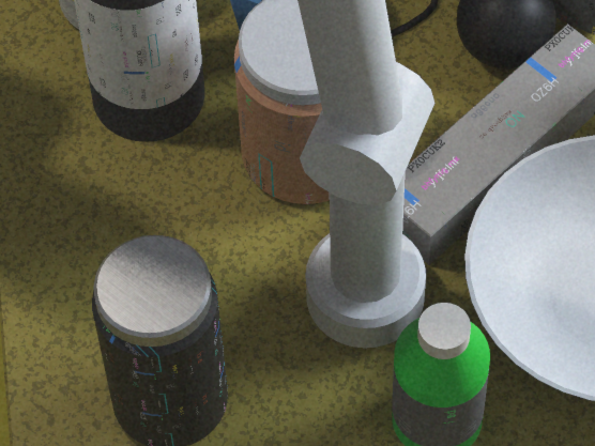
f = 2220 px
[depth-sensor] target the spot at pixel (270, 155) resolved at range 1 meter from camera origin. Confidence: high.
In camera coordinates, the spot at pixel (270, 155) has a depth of 1 meter.
